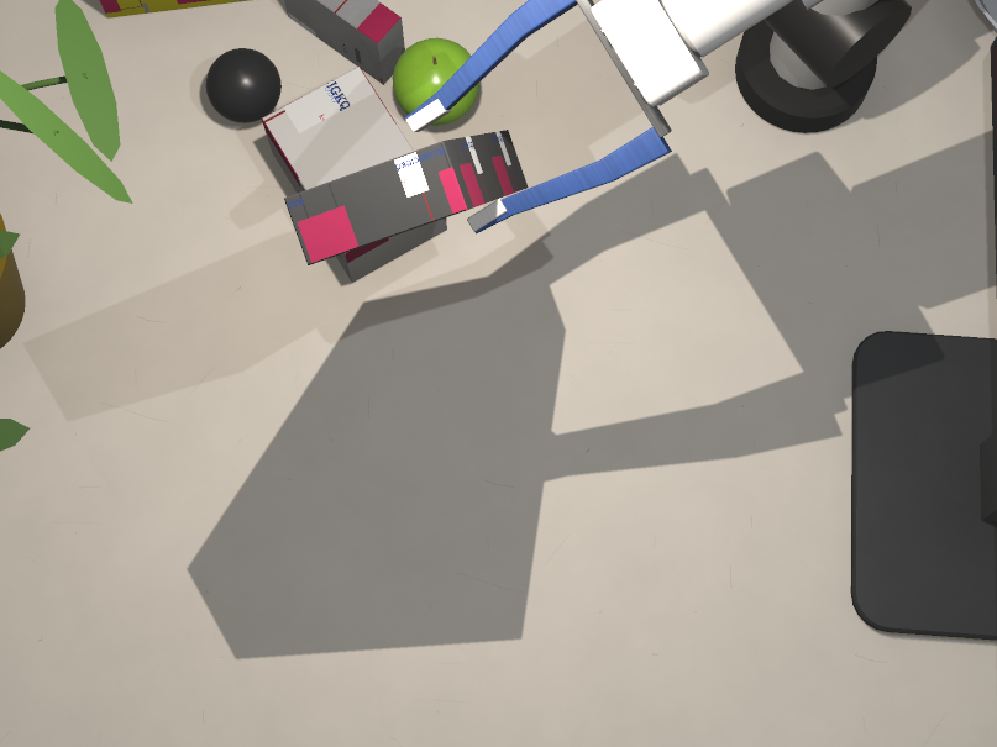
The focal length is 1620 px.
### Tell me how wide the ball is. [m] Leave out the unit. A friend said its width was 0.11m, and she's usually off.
0.05

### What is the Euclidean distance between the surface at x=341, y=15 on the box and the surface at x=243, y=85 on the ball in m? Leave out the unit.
0.09

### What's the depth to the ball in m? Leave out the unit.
1.2

